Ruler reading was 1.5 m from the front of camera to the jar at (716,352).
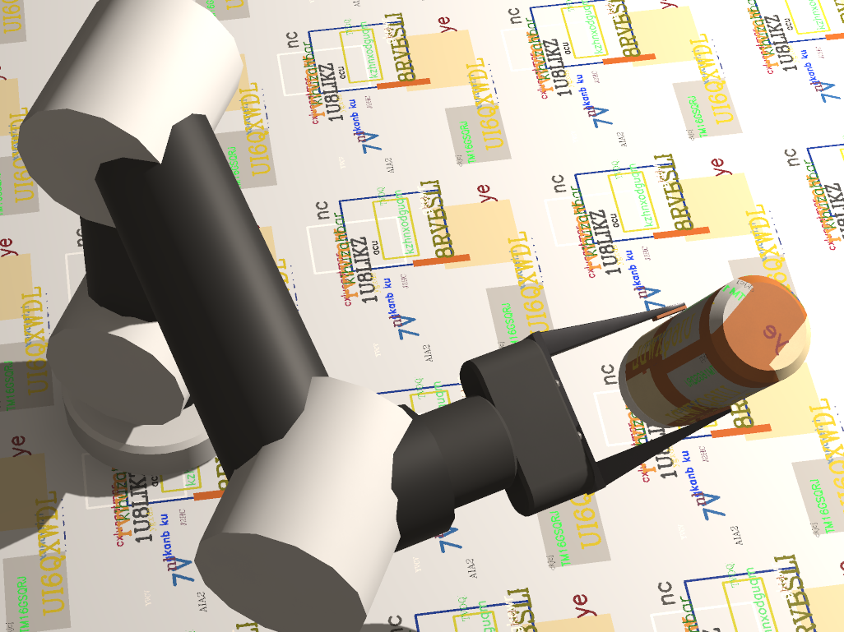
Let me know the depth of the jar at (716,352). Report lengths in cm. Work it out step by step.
Distance = 150.0 cm, as given
There's nothing to calculate: the depth is 150.0 cm.
